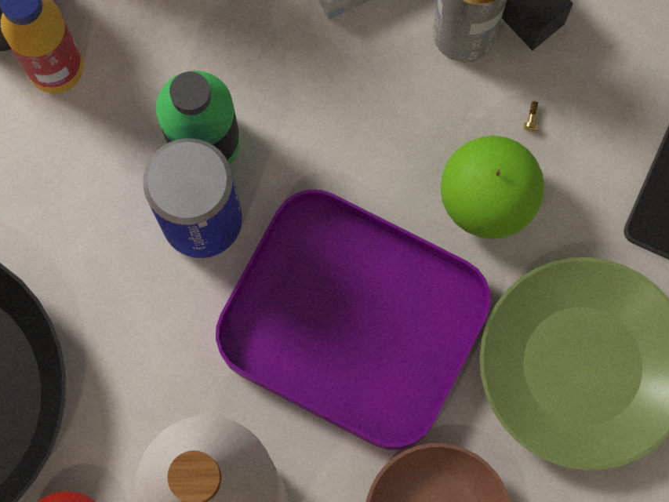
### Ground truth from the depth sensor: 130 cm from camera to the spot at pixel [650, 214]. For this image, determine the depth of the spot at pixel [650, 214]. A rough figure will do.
130 cm

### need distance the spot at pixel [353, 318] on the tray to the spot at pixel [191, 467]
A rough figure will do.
39 cm

